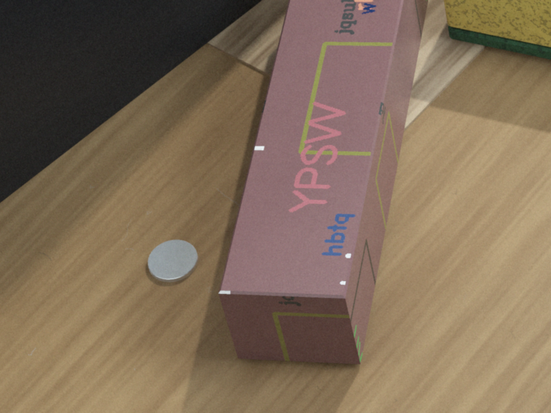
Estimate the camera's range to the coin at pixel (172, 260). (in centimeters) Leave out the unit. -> 82.1
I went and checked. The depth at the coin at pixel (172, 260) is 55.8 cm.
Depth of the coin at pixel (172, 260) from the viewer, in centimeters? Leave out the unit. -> 55.8
